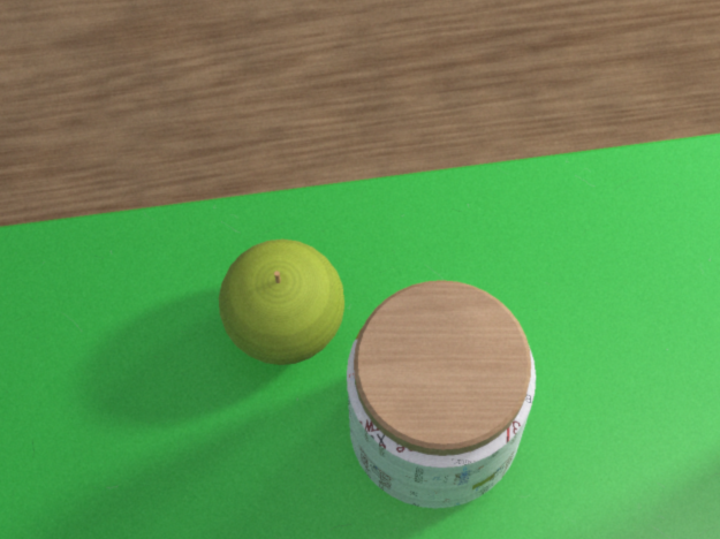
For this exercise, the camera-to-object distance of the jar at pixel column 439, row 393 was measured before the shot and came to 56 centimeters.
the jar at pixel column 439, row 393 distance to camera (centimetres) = 56
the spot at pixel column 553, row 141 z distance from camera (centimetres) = 152.5
